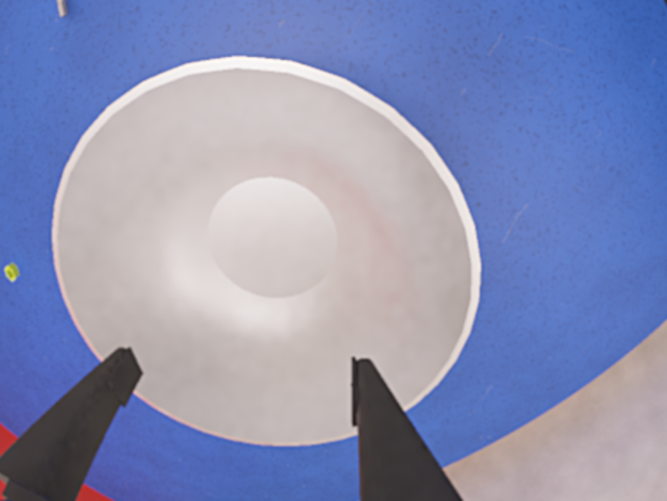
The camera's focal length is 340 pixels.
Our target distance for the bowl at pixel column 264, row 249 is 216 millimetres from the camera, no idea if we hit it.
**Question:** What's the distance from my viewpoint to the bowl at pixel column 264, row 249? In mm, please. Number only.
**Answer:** 190

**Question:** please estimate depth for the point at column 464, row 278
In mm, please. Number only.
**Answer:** 124

